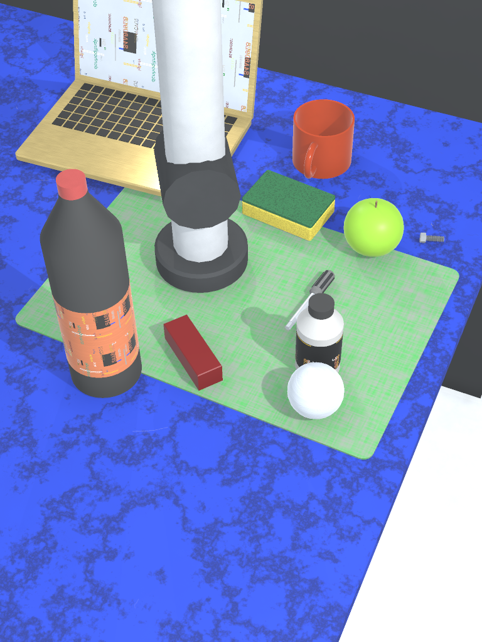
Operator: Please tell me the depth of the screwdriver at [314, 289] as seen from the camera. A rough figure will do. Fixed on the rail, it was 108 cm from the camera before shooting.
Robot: 108 cm
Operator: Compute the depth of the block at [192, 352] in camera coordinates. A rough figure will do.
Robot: 101 cm
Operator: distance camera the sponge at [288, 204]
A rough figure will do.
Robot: 115 cm
